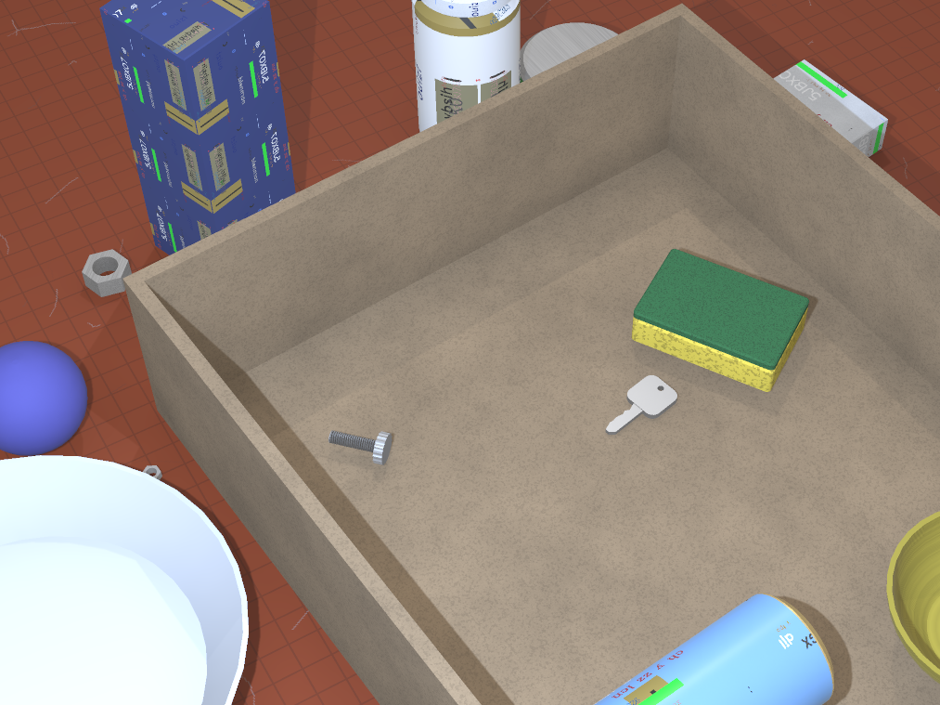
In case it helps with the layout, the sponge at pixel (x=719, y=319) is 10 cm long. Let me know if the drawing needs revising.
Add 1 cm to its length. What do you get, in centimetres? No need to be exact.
11
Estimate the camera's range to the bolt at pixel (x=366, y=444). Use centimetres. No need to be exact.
104
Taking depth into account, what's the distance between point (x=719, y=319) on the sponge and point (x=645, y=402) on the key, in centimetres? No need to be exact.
7
